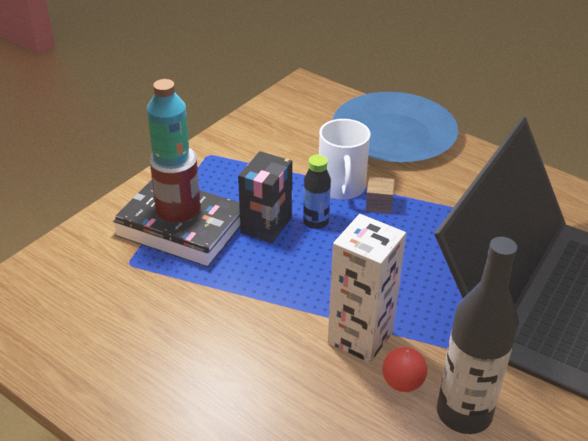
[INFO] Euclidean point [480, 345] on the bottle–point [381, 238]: 197 mm.
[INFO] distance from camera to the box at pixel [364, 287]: 1095 mm.
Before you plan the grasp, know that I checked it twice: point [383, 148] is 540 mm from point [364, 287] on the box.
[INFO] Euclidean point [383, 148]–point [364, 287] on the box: 540 mm.
